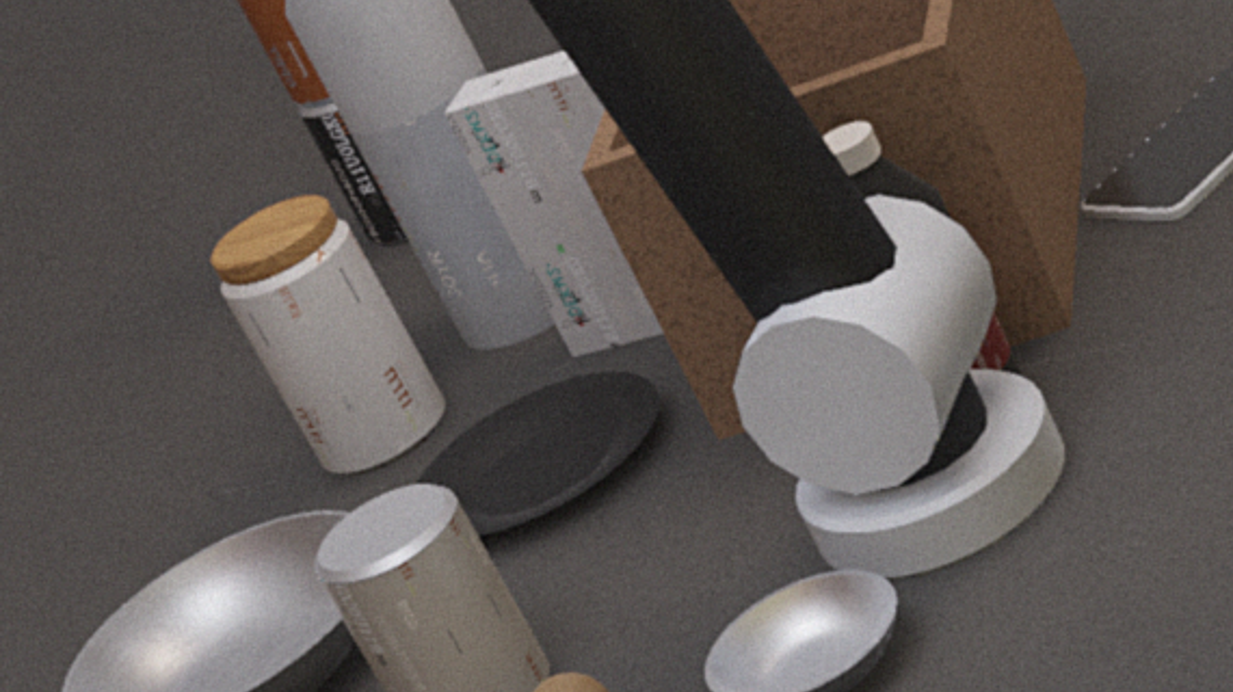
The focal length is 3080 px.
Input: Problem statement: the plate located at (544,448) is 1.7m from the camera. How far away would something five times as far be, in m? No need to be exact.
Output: Going by the figure you gave, it's 8.5m.
